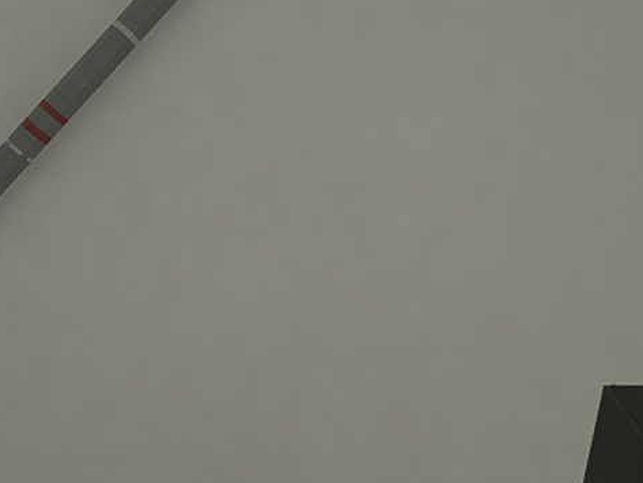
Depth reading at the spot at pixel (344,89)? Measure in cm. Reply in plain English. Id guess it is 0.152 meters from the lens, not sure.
18.5 centimetres, roughly.
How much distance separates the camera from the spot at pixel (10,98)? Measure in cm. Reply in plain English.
Maybe 16.7 centimetres.
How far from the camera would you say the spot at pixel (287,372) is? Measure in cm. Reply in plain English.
About 18.7 centimetres.
